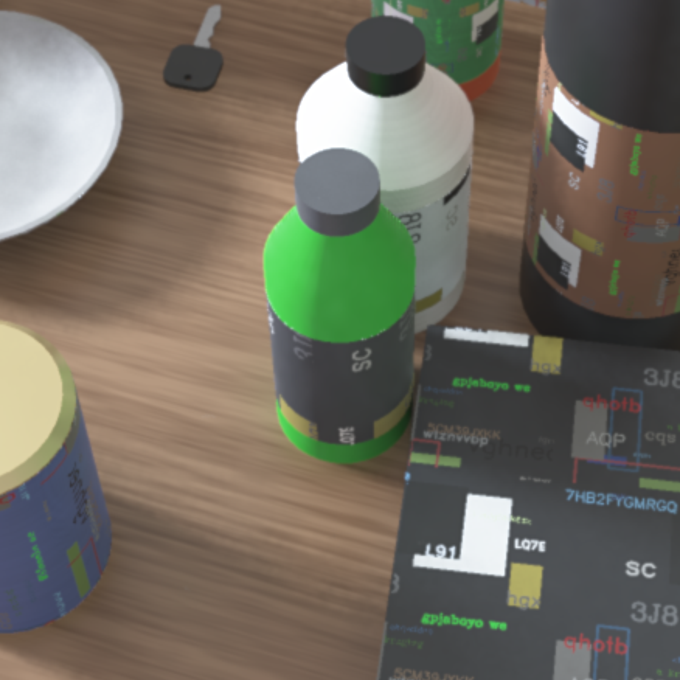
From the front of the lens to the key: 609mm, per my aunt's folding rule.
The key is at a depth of 609mm.
